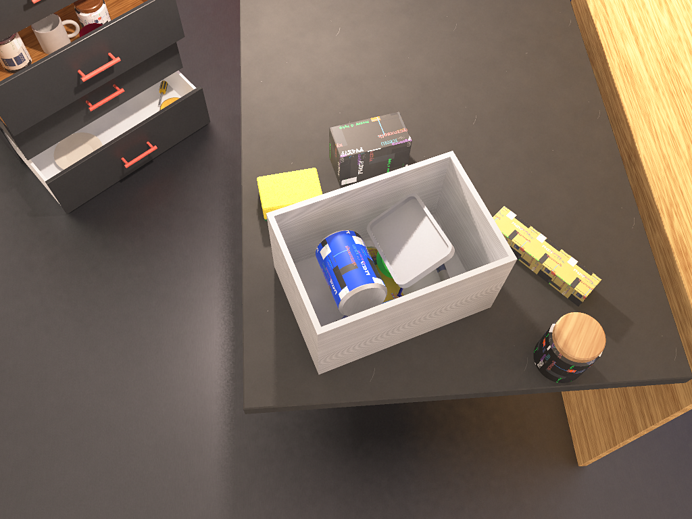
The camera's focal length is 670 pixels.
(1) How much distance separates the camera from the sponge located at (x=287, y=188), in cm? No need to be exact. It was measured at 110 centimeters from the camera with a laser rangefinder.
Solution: That's given as 110 centimeters.
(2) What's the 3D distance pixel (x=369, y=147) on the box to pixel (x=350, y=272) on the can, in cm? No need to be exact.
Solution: It comes to 28 centimeters.
